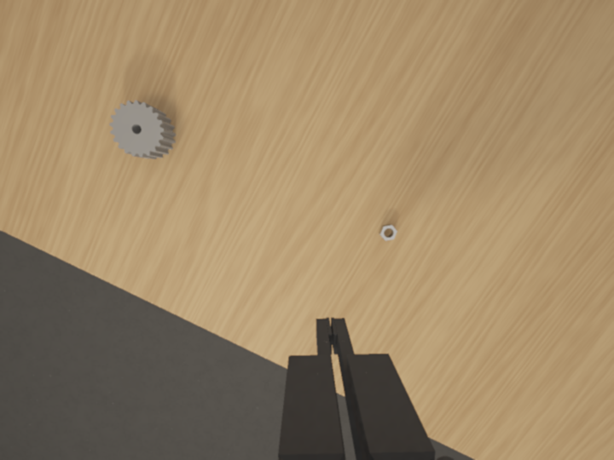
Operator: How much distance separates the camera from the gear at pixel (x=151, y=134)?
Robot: I'd estimate 194 mm.
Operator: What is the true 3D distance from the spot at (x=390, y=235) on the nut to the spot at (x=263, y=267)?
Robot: The distance is about 119 mm.
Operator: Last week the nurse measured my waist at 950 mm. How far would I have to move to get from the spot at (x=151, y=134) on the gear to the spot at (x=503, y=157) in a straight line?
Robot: Around 289 mm, point to point.
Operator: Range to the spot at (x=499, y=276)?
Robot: 235 mm from the camera.
